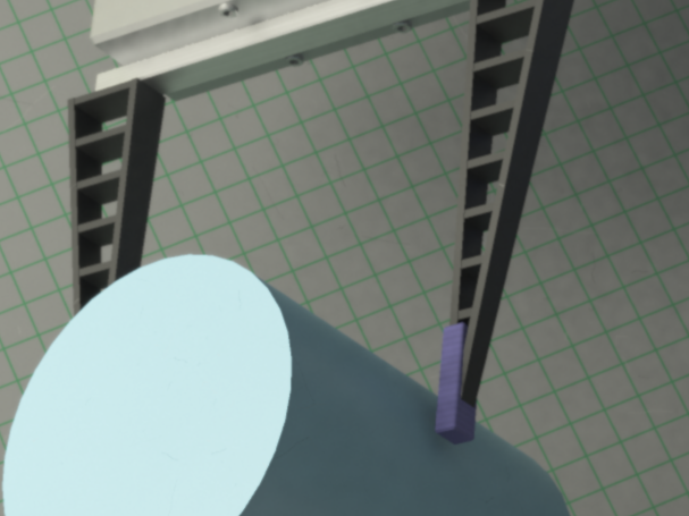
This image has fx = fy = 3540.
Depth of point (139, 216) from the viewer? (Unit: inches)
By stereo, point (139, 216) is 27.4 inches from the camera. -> 27.4
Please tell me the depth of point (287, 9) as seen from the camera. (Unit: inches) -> 27
